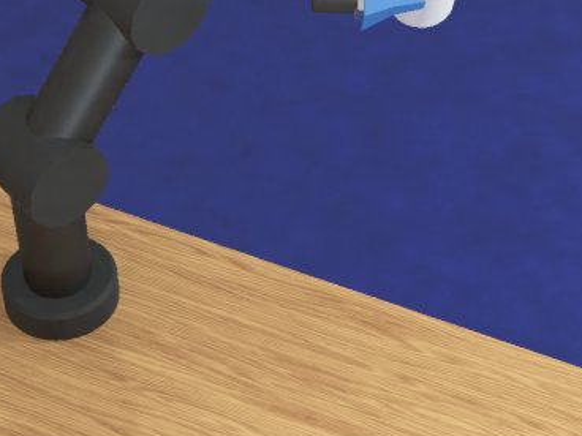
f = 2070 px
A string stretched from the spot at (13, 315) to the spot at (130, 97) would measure 146cm.
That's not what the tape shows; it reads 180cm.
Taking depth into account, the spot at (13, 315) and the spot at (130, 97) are 180cm apart.
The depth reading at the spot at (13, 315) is 223cm.
